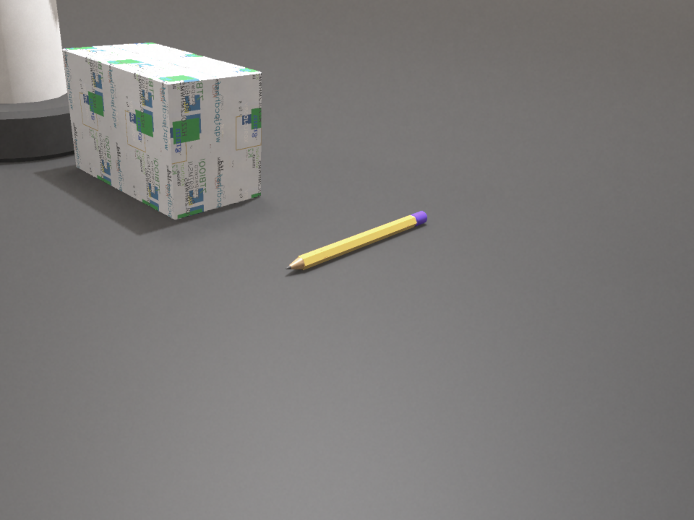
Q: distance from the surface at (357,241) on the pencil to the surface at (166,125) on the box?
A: 122 mm
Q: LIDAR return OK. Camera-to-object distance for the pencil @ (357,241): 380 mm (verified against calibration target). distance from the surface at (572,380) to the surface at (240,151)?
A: 248 mm
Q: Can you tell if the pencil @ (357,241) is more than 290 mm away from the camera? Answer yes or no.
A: yes
